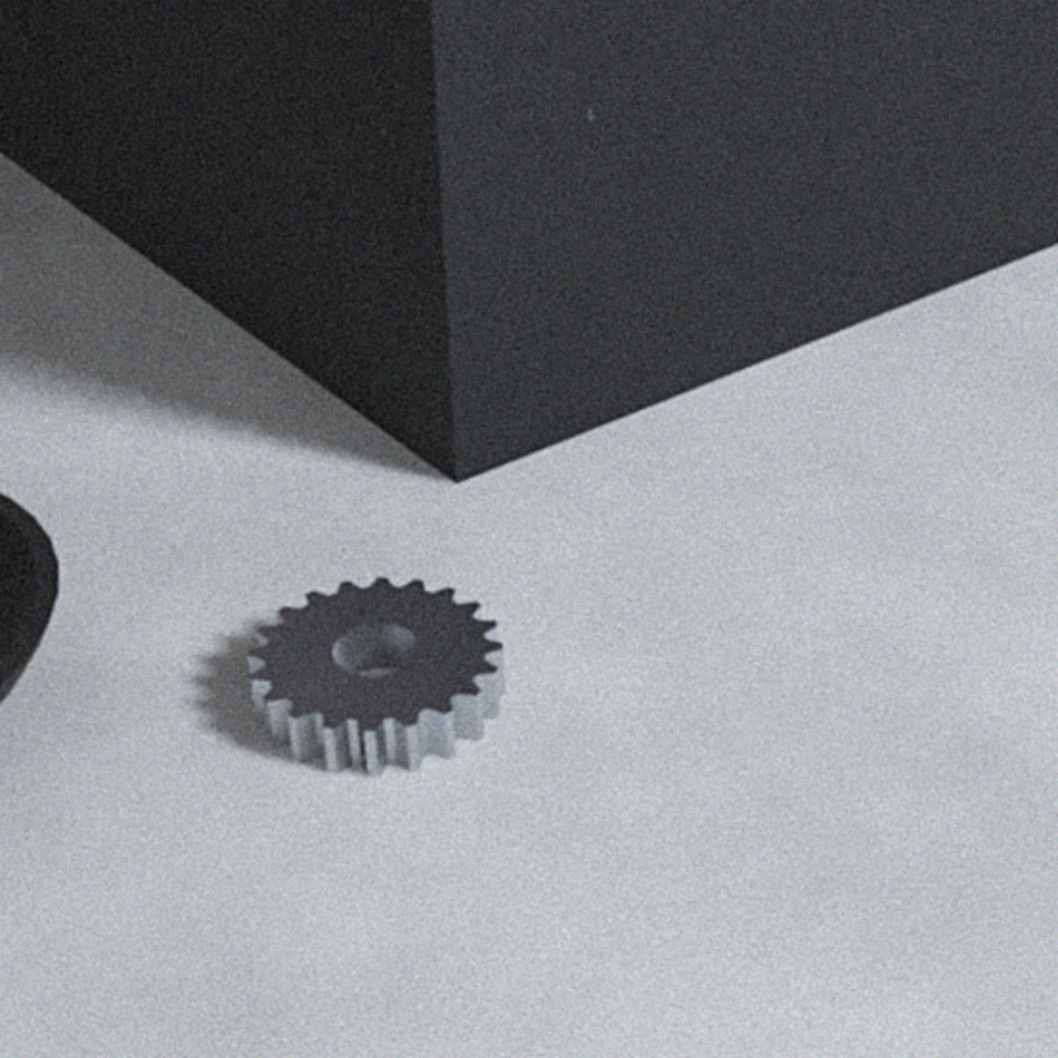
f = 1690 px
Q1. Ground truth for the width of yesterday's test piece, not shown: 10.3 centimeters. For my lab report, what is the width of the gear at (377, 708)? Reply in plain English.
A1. For the gear at (377, 708), the width is 3.4 centimeters.

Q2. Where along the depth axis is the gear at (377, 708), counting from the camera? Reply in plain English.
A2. Relative to the camera, the gear at (377, 708) sits at a depth of 22.5 centimeters.

